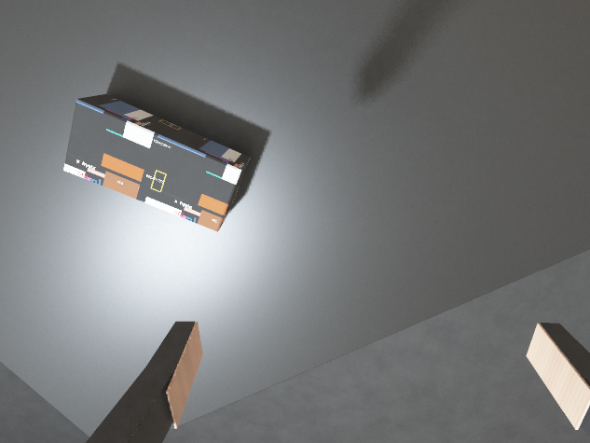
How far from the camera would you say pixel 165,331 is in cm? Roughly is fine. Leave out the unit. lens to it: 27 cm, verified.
27
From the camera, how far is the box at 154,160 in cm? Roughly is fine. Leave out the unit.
19
